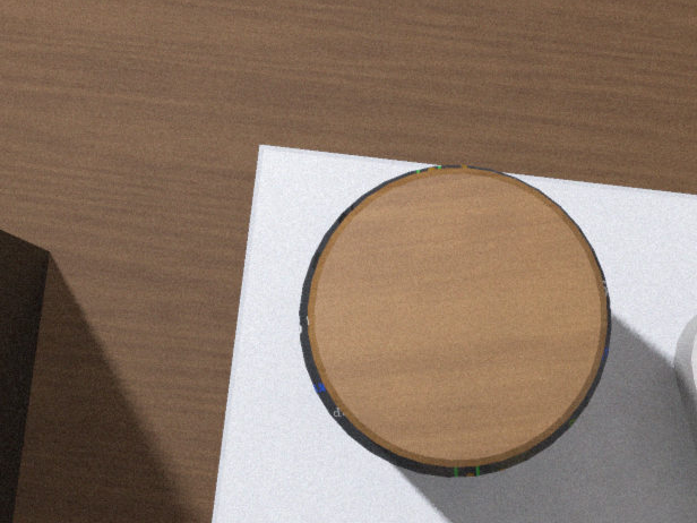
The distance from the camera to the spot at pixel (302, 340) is 448 millimeters.
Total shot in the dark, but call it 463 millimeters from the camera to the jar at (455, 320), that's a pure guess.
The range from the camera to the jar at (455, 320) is 428 millimeters.
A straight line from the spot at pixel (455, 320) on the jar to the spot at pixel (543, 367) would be 27 millimeters long.
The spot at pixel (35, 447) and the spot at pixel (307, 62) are 402 millimeters apart.
